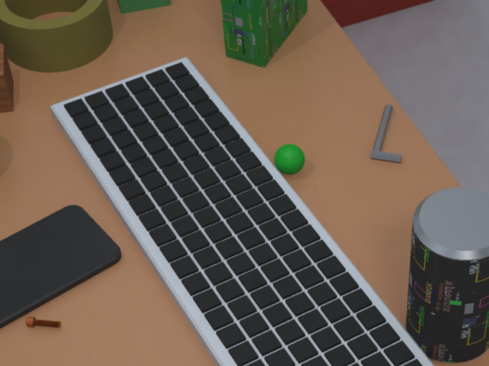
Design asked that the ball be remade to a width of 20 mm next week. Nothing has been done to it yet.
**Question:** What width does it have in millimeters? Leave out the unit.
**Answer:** 24

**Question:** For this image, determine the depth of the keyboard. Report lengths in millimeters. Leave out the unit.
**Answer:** 880

